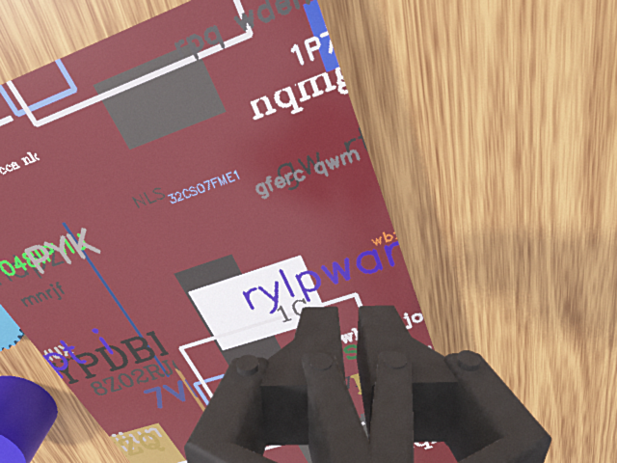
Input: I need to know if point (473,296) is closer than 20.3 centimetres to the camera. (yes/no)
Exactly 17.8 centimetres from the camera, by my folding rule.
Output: yes
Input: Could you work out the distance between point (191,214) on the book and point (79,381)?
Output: approximately 8 centimetres
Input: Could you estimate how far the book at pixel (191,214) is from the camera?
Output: approximately 13.8 centimetres
